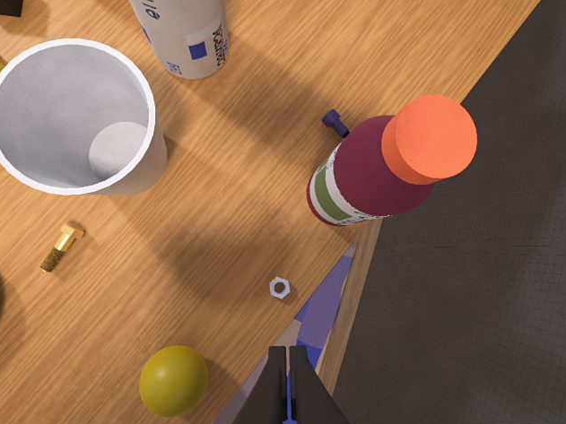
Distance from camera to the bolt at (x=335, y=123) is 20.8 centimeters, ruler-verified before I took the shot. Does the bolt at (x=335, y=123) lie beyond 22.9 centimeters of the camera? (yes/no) No.
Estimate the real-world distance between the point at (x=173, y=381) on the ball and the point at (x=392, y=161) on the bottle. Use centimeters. ~13.7 centimeters.
